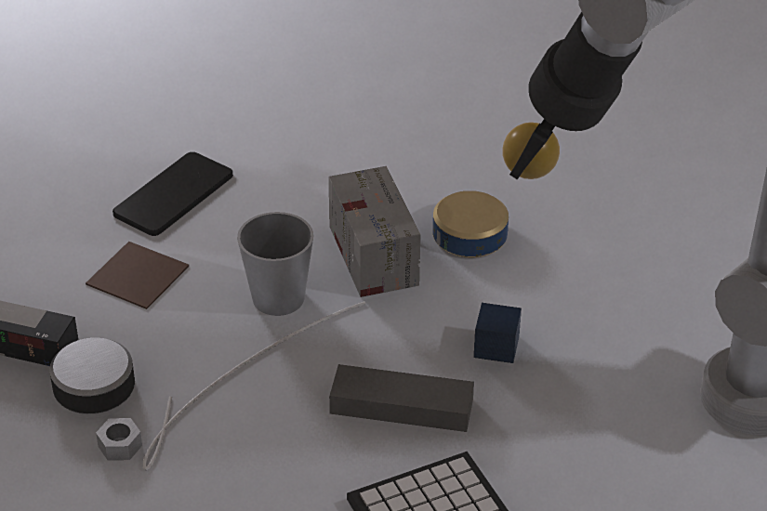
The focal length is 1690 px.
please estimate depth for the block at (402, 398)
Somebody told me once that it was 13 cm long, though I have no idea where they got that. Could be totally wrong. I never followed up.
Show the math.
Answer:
True span: about 14.2 cm
Endpoints: (331, 388), (470, 406)
Apparent span = sqrt((470 - 331)^2 + (406 - 388)^2) = 140 px
Distance from the camera = focal length * true span / apparent span = 1690 * 14.2 / 140 = 171.4 cm
